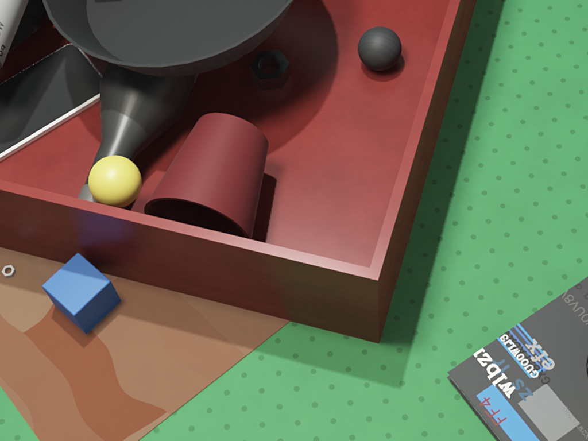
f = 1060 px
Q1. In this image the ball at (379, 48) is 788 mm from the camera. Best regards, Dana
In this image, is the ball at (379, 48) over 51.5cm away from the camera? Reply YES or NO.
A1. YES

